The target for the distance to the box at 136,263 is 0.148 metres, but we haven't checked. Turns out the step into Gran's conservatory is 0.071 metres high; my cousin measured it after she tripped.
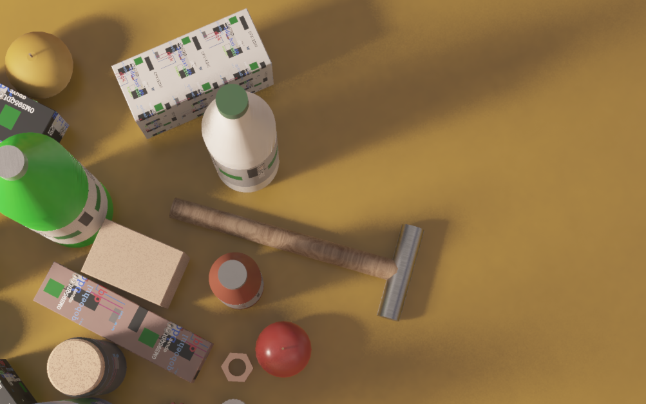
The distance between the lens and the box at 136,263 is 1.235 metres.
